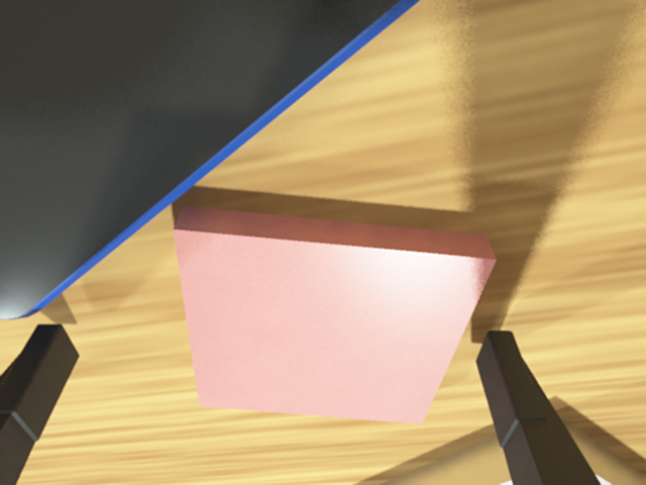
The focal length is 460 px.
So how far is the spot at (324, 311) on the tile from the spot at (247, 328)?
1.8 cm

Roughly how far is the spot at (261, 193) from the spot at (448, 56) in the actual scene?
4 cm

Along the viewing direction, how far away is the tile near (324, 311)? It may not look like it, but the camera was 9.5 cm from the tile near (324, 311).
9.5 cm

